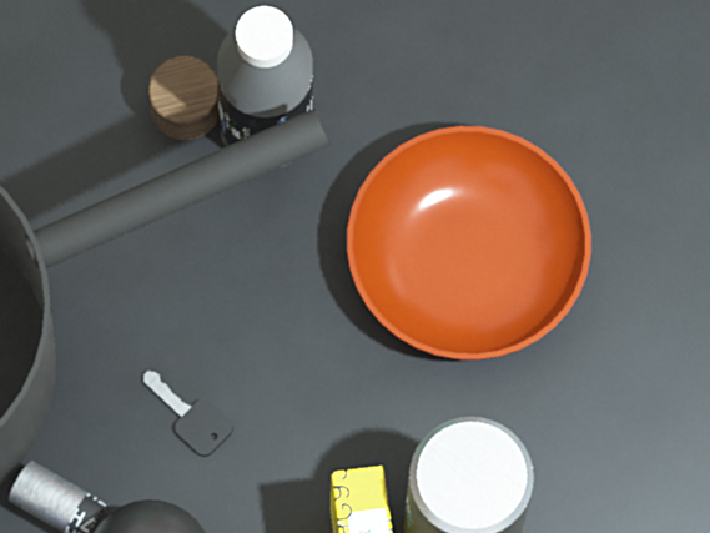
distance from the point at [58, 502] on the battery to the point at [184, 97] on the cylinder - 24 centimetres
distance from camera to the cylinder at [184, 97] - 236 centimetres
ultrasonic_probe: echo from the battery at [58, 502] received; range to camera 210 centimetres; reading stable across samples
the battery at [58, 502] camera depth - 210 centimetres
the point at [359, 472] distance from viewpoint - 205 centimetres
